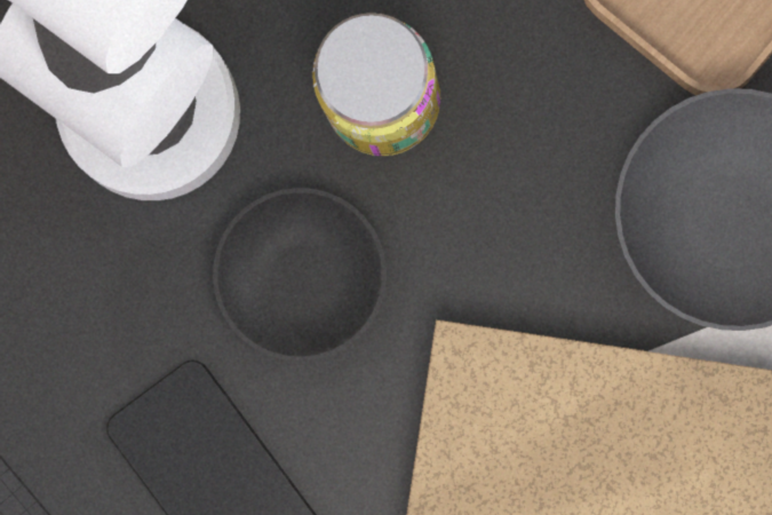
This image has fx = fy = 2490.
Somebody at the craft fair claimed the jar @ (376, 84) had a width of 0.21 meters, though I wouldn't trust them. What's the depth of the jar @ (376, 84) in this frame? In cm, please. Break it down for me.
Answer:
Real size ~ 7.3 cm
Opposite edges: (324, 111), (431, 57)
Apparent size = sqrt((431 - 324)**2 + (111 - 57)**2) = 120 px
Depth = focal length * real size / apparent size = 2490 * 7.3 / 120 = 151.5 cm
